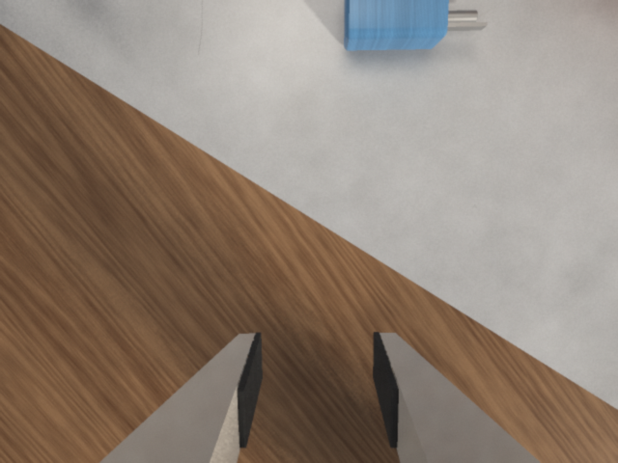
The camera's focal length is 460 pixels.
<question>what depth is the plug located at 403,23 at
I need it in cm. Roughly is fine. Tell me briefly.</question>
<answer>Roughly 17 centimetres.</answer>
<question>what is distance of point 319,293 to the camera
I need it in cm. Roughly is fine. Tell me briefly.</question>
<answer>It's roughly 22 centimetres from the lens.</answer>
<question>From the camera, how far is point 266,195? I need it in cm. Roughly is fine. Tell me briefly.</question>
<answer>21 centimetres from the camera.</answer>
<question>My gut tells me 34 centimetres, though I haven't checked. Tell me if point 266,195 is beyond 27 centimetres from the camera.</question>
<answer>No.</answer>
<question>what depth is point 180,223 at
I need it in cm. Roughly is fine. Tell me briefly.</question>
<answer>21 centimetres, roughly.</answer>
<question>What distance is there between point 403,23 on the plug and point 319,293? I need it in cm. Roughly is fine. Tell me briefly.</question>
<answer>Approximately 12 centimetres.</answer>
